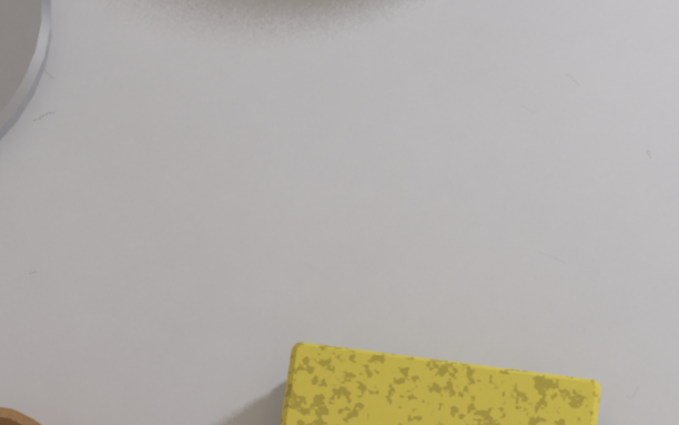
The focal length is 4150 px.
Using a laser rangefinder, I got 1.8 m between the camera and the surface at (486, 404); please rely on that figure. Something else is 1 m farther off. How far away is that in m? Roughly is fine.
It works out to 2.8 m.
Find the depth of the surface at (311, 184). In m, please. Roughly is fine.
It's 1.9 m away.
